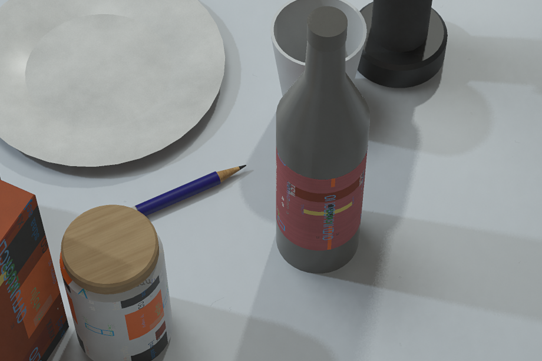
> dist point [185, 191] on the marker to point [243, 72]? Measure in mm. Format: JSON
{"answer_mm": 159}
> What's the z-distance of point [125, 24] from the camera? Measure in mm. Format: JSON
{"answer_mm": 1419}
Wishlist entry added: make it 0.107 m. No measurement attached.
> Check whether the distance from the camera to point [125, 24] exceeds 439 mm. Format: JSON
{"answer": true}
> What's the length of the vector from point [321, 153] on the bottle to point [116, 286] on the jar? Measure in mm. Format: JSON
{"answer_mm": 191}
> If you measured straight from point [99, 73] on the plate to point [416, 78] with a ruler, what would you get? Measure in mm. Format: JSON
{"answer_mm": 312}
